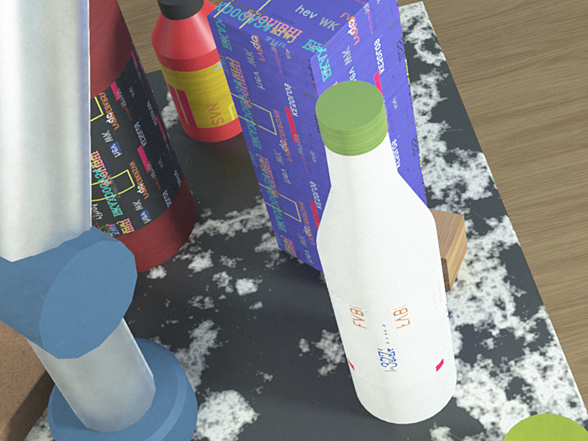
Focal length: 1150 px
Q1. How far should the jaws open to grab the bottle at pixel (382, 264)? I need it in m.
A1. Around 0.058 m across.

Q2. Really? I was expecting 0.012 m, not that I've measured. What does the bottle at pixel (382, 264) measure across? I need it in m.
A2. Approximately 0.058 m.

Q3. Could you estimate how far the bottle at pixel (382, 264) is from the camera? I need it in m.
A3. The camera is 0.55 m from the bottle at pixel (382, 264).

